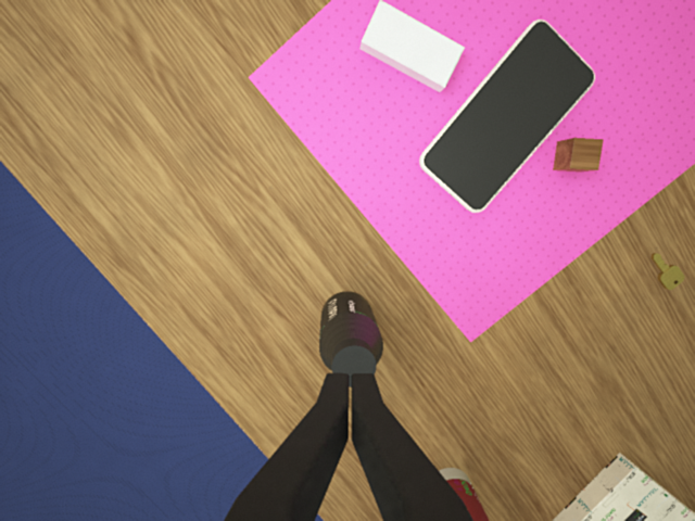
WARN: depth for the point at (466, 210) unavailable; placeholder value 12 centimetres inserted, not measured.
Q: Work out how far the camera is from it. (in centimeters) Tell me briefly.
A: Along the camera's viewing axis, the point at (466, 210) is 34 centimetres out.
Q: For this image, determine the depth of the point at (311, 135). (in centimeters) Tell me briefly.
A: The distance from the camera to the point at (311, 135) is 32.2 centimetres.
